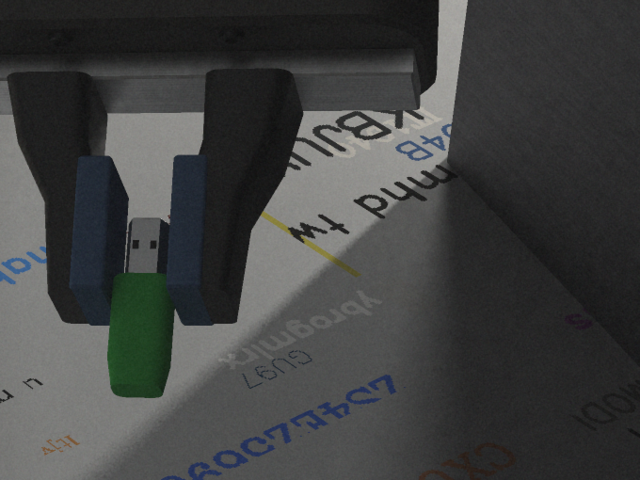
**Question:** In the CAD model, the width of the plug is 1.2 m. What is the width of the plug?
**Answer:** That 1.2 m doesn't fit this picture. I'd estimate 1.2 cm.

